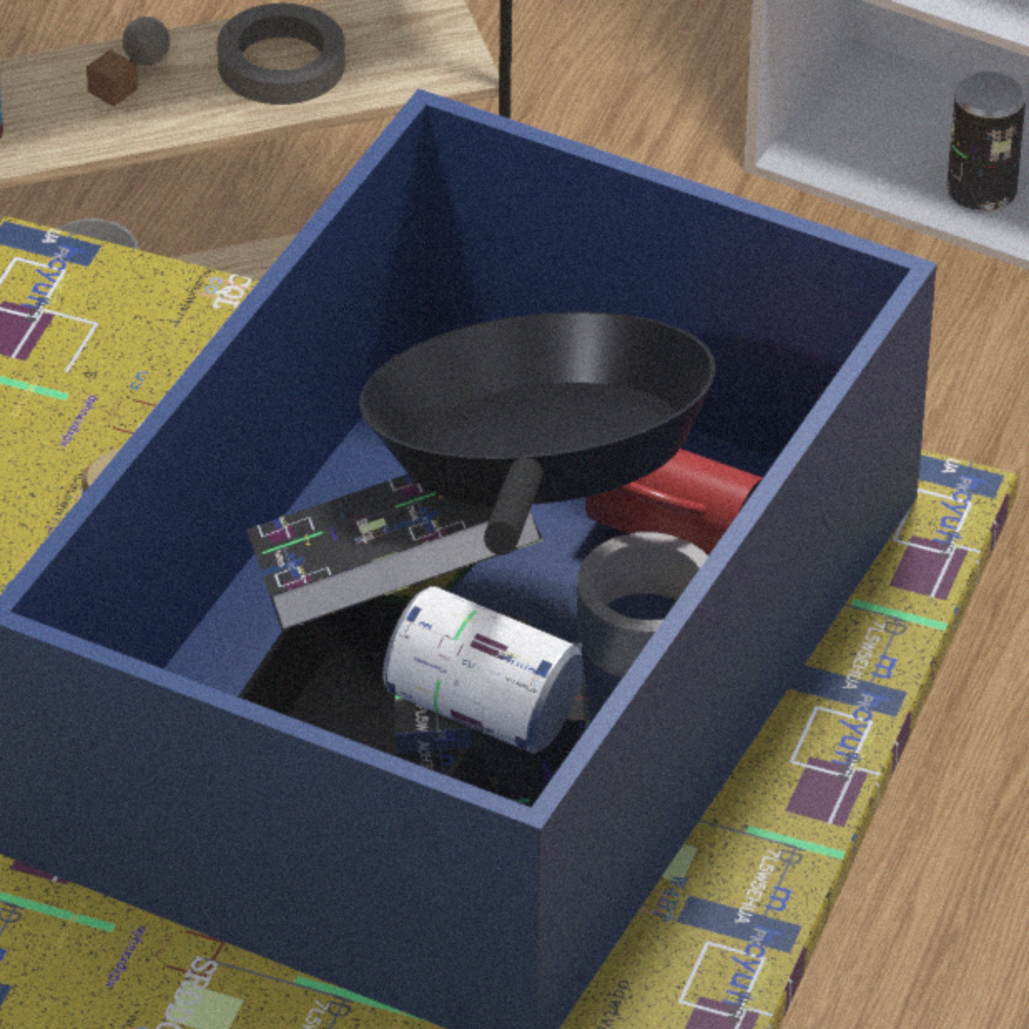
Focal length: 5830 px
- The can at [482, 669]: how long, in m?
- My estimate is 0.12 meters.
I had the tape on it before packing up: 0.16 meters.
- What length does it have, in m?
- Using the given value, 0.16 meters.
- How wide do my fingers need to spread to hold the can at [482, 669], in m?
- 0.1 meters
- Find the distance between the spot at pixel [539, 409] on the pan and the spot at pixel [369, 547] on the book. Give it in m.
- 0.25 meters
